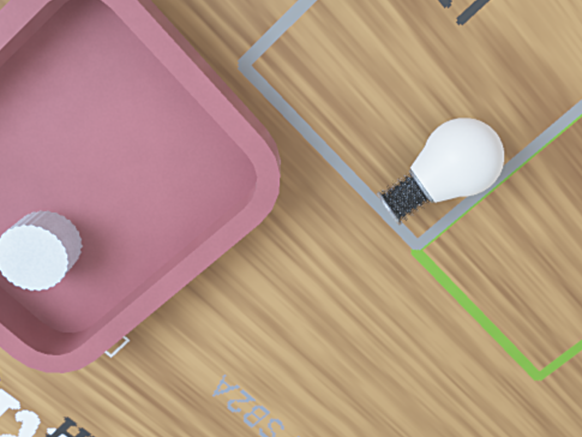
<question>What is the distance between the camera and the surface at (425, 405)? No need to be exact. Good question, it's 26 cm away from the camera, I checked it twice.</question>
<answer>26 cm</answer>
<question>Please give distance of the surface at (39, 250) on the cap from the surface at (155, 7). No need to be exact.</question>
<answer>9 cm</answer>
